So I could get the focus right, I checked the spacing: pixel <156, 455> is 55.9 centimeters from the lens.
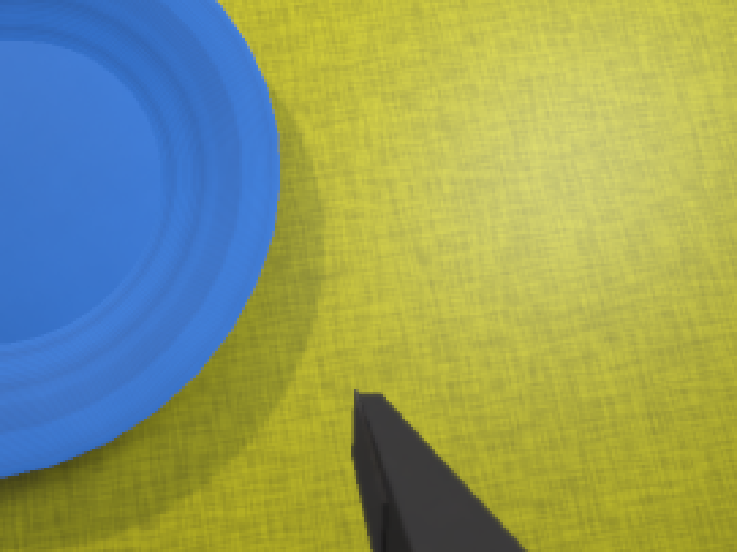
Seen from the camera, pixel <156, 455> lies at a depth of 55.9 centimeters.
